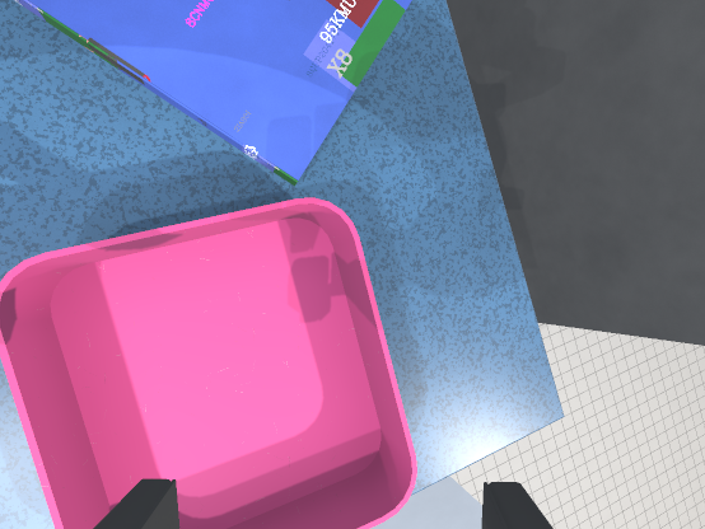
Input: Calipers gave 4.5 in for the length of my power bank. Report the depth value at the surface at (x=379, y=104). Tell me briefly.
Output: The camera is 10.4 in from the surface at (x=379, y=104).
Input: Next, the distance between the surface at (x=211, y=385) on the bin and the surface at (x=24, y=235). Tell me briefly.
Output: roughly 4.8 in
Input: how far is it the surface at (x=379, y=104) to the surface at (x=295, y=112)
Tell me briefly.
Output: That's roughly 2.3 in.
